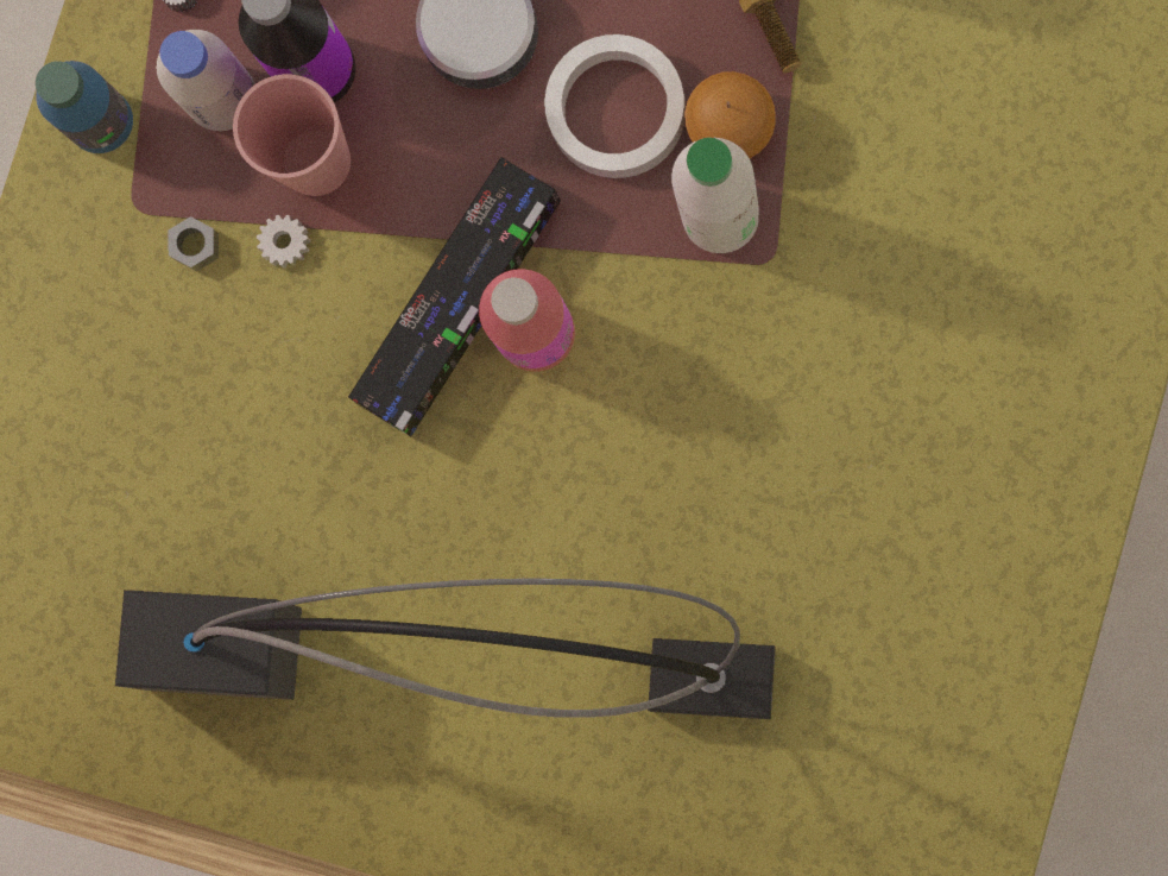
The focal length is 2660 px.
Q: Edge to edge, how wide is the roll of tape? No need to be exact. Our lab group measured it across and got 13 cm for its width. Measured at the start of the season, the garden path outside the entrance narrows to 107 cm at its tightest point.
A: 13 cm
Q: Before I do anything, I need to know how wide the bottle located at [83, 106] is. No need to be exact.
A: 6 cm
